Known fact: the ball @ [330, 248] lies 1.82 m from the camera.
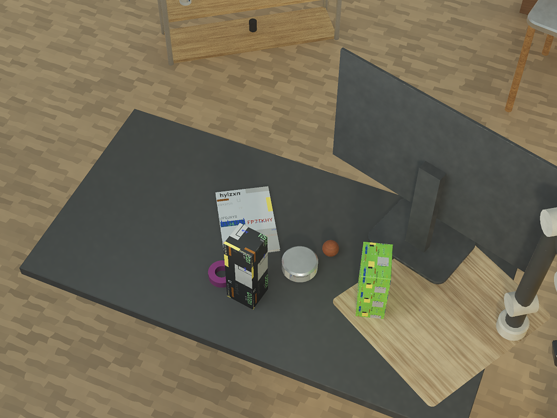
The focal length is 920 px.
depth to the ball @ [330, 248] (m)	1.82
